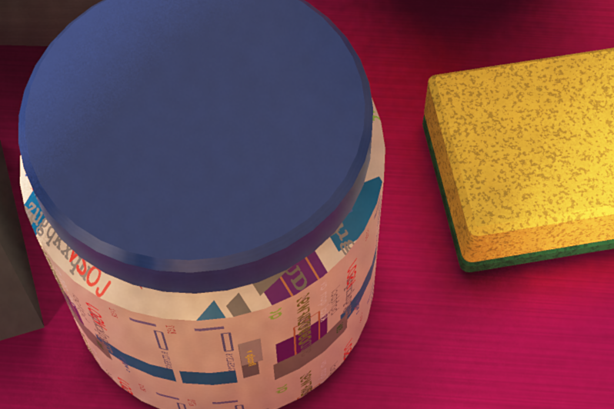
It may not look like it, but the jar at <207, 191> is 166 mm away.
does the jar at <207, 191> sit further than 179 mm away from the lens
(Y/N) N.
